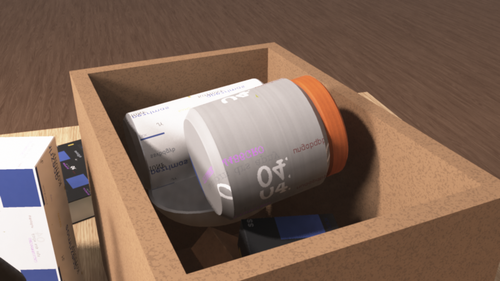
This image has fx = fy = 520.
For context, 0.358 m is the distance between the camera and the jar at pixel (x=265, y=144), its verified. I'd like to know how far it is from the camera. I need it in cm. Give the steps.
Depth: about 35.8 cm (as stated)
So the depth is 35.8 cm.
